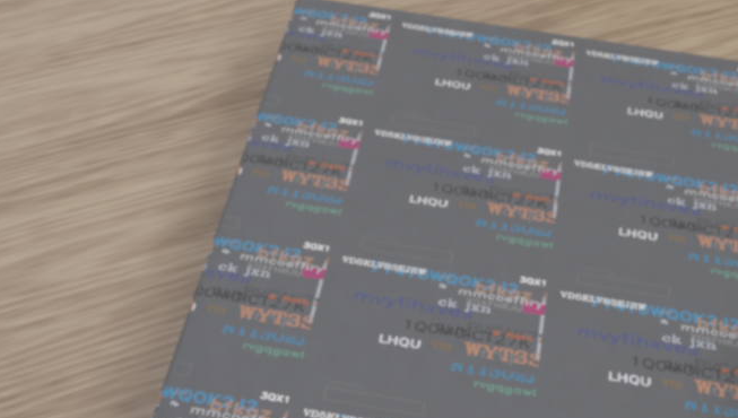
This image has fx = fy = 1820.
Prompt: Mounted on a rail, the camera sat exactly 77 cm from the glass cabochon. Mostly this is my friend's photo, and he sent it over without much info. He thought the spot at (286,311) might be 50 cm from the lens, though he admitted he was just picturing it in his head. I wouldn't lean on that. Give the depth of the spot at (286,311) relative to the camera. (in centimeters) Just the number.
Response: 45.7

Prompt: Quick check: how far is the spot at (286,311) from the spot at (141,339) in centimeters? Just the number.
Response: 4.1

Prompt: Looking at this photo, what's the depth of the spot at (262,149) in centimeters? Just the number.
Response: 50.9

